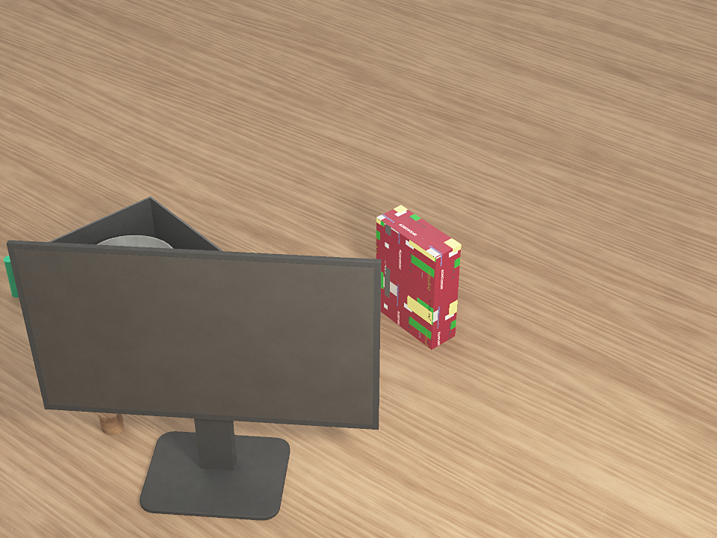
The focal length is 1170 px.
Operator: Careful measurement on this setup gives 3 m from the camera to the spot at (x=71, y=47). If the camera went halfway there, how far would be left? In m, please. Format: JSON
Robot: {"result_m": 1.5}
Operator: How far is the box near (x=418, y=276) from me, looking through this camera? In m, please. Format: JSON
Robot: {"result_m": 2.02}
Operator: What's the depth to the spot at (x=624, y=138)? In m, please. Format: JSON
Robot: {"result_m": 2.65}
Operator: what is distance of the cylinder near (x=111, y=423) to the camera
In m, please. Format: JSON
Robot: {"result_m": 1.9}
